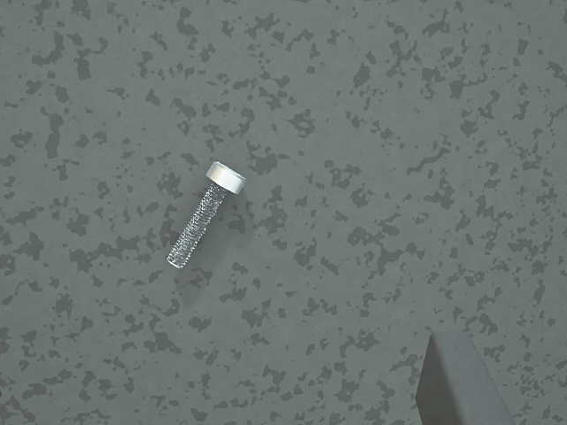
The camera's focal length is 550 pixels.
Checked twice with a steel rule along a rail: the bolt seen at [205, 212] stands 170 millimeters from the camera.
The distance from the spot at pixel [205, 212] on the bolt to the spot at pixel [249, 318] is 42 millimeters.
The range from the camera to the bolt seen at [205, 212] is 170 millimeters.
